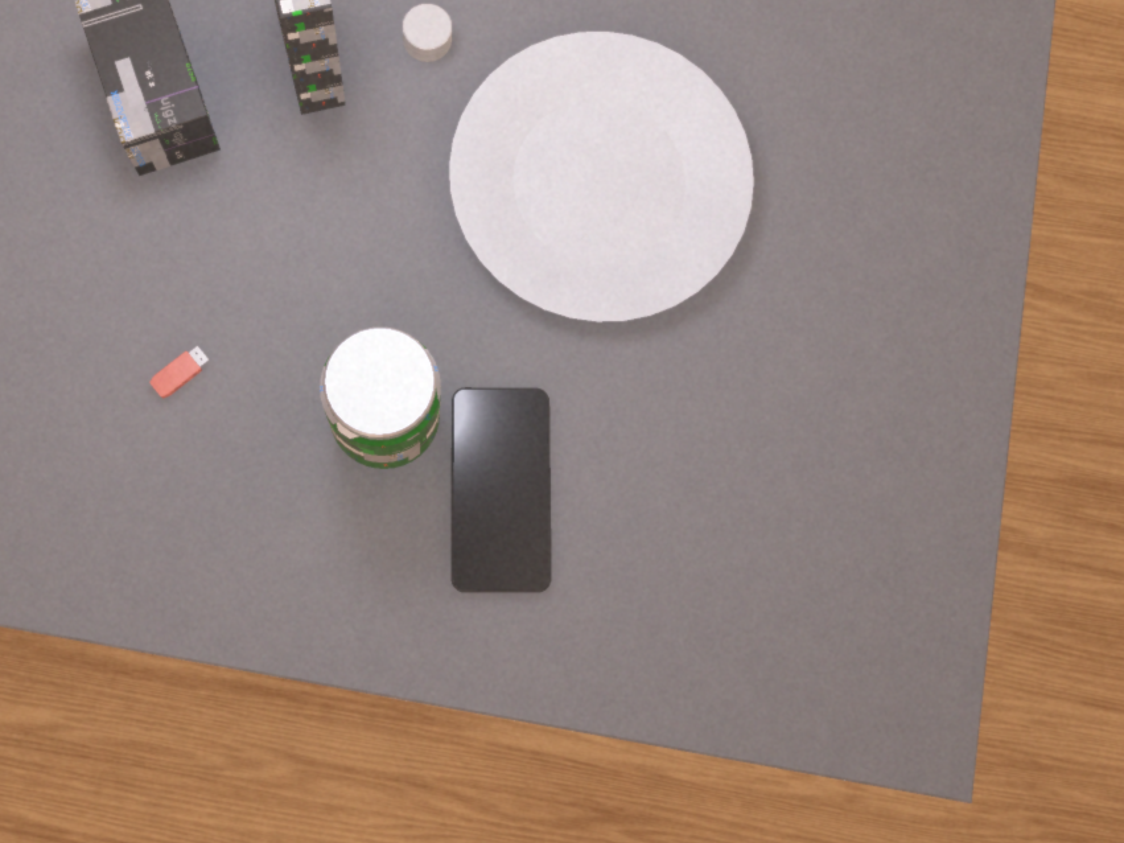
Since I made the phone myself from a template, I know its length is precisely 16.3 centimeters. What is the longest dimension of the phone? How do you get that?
Real size = 16.3 cm (as stated)
No estimate is needed, so the answer is 16.3 cm.
